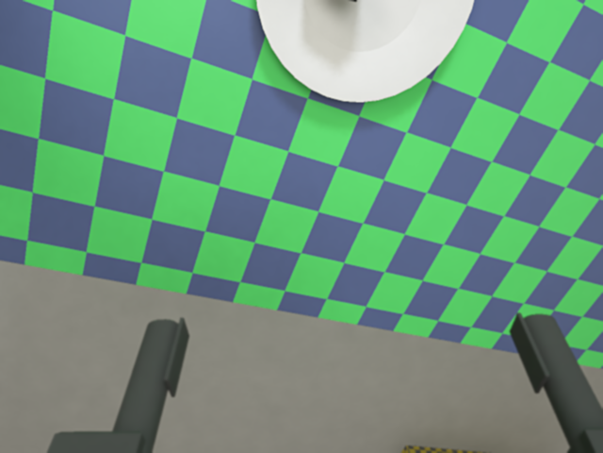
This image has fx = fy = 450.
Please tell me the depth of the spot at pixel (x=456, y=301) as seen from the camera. 52.2 centimetres.
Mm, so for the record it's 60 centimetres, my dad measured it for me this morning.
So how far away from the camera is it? 60 centimetres.
